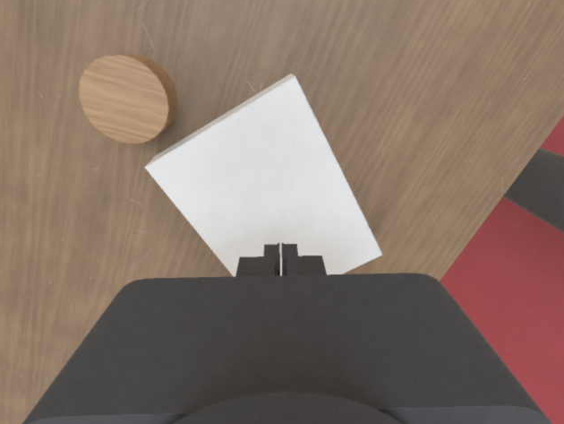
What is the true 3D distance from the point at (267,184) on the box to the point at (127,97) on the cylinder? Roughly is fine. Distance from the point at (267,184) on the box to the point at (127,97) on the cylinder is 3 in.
3 in

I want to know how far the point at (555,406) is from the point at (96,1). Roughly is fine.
around 22 in

